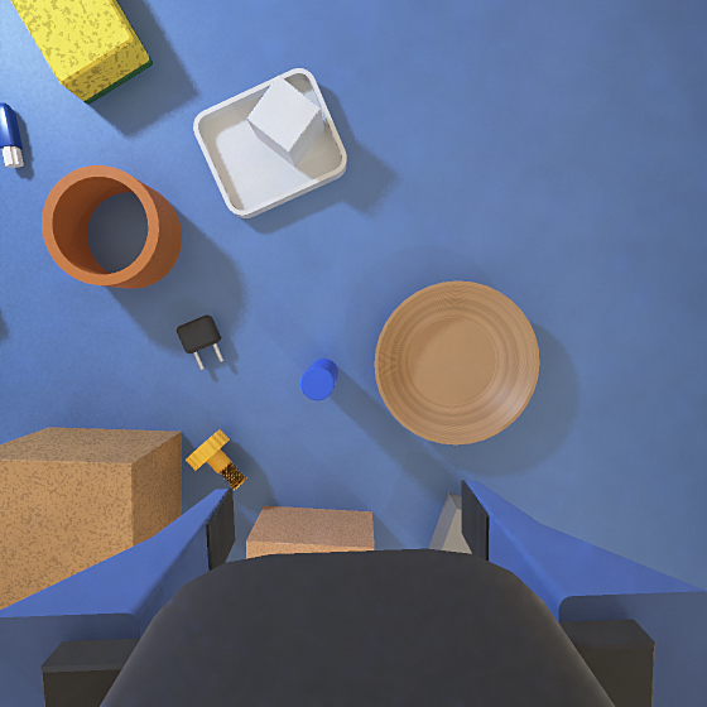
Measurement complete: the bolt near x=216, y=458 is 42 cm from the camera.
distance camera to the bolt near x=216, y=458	42 cm
